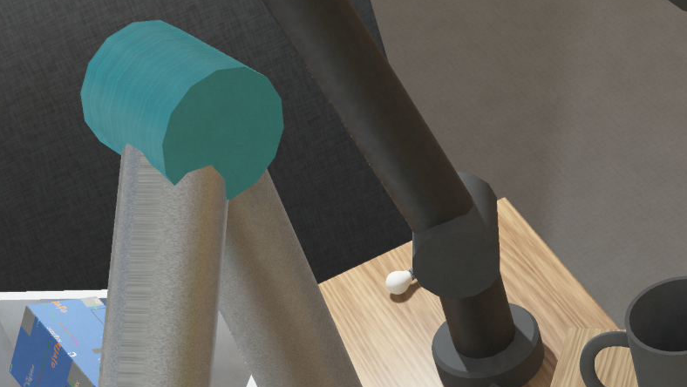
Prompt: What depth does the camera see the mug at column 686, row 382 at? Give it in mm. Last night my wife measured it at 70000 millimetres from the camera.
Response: I think there's been a mix-up: it looks like 1185 millimetres, not 70000 millimetres.

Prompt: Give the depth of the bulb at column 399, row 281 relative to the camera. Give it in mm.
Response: ~1883 millimetres

